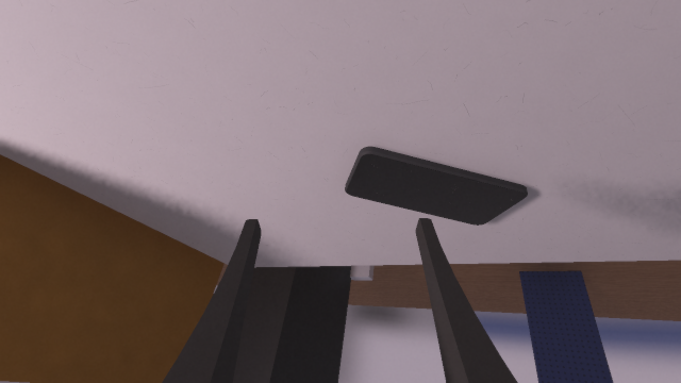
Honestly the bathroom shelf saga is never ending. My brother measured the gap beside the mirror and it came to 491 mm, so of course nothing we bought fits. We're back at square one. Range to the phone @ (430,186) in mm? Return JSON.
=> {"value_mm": 267}
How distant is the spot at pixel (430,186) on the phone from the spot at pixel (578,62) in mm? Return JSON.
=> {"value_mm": 134}
